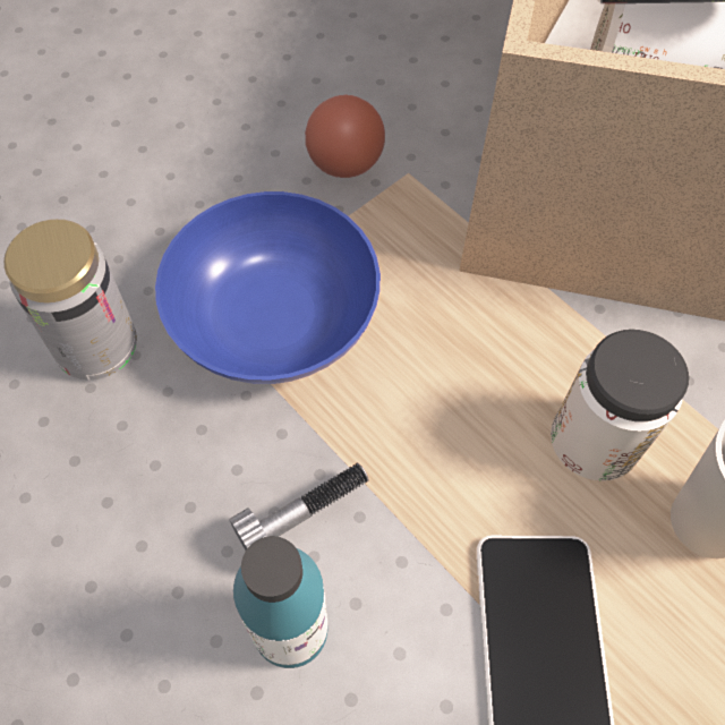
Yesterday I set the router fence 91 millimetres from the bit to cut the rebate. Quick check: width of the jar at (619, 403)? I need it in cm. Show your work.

Depth ~ 52.6 cm
Edges: (578, 372), (657, 436)
Size in pixels = sqrt((657 - 578)**2 + (436 - 372)**2) = 102 px
Focal length ~ 860 px
Real size = depth * size in pixels / focal length = 52.6 * 102 / 860 = 6.2 cm
